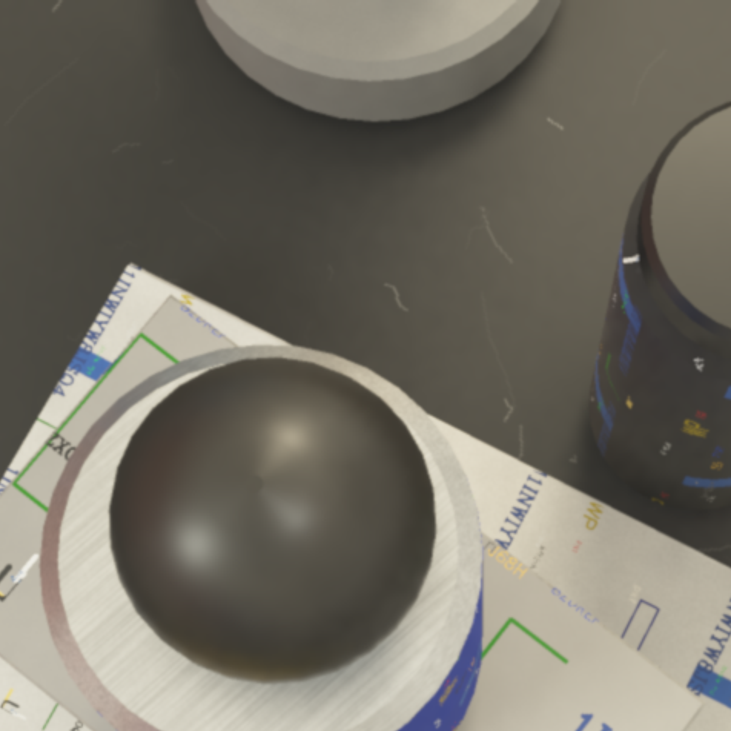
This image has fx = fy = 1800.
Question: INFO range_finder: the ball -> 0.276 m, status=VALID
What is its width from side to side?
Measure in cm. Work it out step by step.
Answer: Distance from the camera ≈ 27.6 cm (from the question)
Opposite edges: (120, 459), (424, 581)
Apparent size = √((424 − 120)² + (581 − 459)²) = 328 px
Actual size = distance from the camera × apparent size / focal length = 27.6 × 328 / 1800 = 5.0 cm
